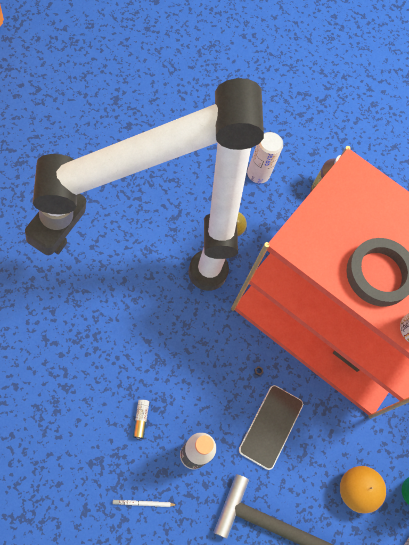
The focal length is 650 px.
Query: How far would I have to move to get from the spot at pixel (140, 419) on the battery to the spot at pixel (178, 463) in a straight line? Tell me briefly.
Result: My estimate is 10.9 centimeters.
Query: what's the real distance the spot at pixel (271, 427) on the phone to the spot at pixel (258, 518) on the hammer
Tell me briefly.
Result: Estimated: 16.9 centimeters.
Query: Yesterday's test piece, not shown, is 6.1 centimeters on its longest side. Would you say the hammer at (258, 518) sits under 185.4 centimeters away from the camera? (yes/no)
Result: Yes
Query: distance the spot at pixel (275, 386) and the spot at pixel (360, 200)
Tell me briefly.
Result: About 41.7 centimeters.
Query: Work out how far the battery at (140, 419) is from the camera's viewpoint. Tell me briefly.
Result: That's 123 centimeters.
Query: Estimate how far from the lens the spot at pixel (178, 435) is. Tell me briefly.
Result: The camera is 124.8 centimeters from the spot at pixel (178, 435).
